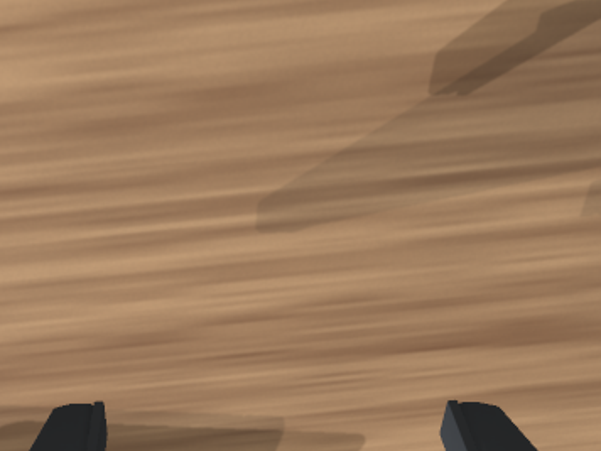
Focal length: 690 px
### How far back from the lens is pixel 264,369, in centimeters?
Approximately 15 cm.

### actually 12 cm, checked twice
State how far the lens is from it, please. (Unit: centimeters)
12 cm.

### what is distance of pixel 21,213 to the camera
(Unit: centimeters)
Approximately 10 cm.

